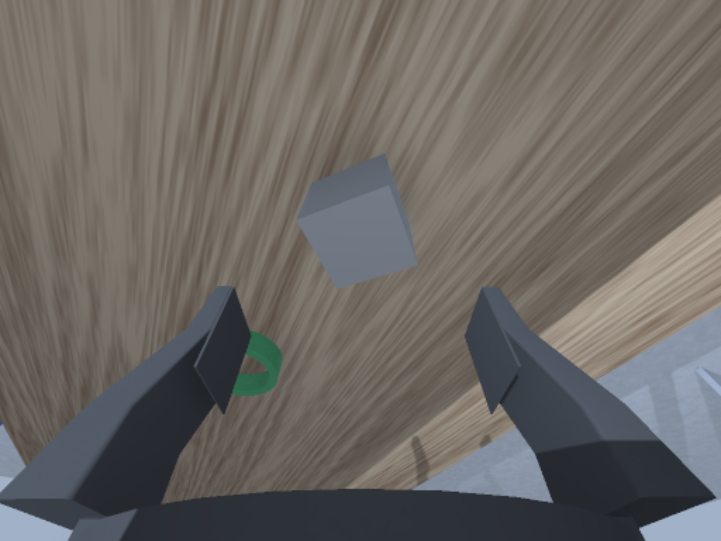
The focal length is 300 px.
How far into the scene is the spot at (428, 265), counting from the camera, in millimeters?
Maybe 265 mm.
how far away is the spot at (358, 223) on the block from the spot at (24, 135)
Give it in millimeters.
approx 240 mm
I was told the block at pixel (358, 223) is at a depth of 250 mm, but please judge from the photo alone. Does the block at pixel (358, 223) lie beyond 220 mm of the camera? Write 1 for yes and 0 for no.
0
